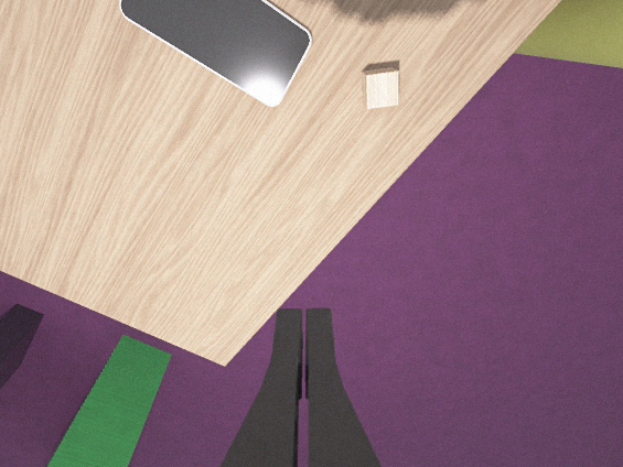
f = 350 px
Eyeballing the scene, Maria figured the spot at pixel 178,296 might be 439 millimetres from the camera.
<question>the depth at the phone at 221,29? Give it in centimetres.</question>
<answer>31 centimeters</answer>
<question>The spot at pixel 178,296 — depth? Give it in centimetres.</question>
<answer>47.7 centimeters</answer>
